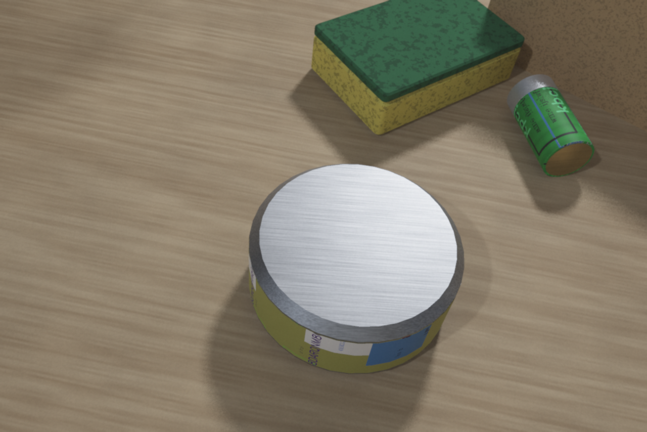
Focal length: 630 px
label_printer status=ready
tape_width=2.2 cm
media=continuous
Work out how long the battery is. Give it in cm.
5.5 cm
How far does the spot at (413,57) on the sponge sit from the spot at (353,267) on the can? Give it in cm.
14 cm
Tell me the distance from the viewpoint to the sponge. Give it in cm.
32.5 cm
